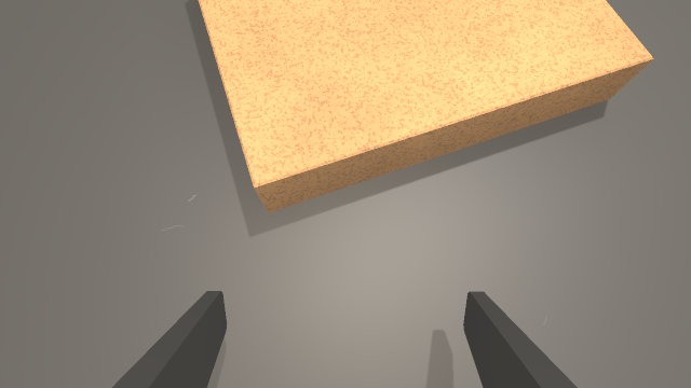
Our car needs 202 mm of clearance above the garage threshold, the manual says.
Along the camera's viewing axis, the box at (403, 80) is 150 mm out.
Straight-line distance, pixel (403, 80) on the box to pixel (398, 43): 19 mm.
